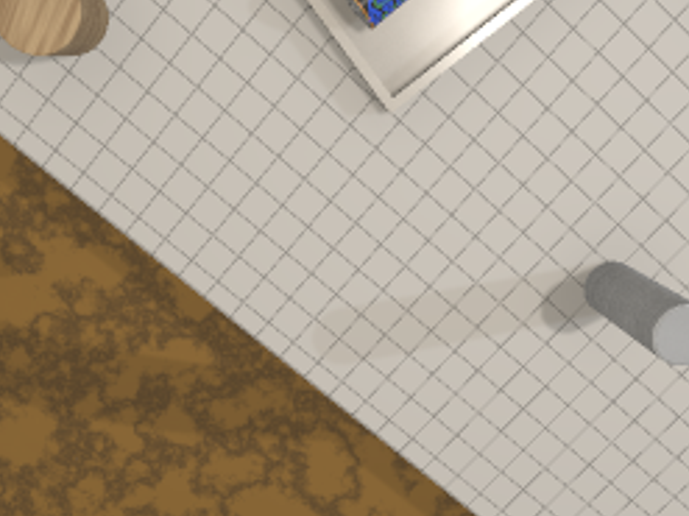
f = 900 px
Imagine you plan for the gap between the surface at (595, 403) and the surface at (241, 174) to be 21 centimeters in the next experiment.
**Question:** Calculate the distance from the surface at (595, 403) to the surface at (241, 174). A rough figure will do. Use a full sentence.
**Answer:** Measured point to point, the surface at (595, 403) and the surface at (241, 174) are 23 centimeters apart.

